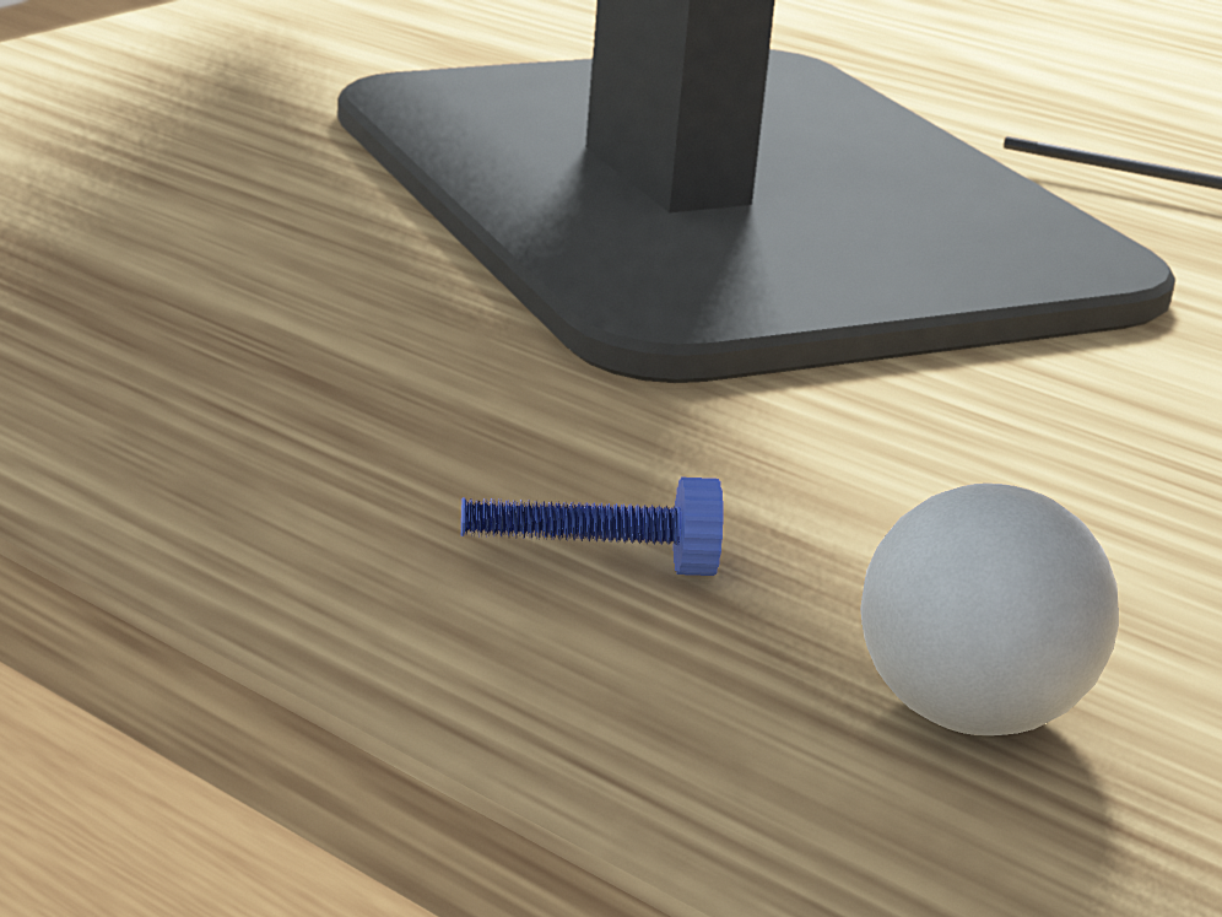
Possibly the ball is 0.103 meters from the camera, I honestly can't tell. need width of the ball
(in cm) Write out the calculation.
Distance ~ 37.7 cm
Edges: (860, 610), (1118, 610)
Size in the image = 1118 - 860 = 258 px
Focal length ~ 2210 px
Physical size = distance * size in the image / focal length = 37.7 * 258 / 2210 = 4.4 cm
